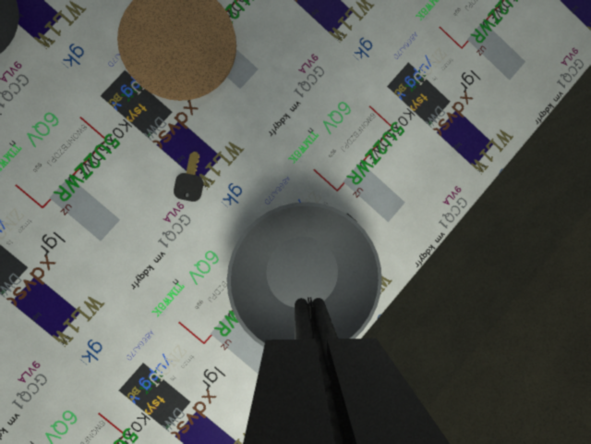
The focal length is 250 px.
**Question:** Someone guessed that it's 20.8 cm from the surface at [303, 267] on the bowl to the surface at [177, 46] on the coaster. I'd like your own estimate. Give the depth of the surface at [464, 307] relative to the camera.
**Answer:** About 42.8 cm

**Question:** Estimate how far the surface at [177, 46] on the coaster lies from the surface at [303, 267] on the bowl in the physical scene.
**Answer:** About 23 cm

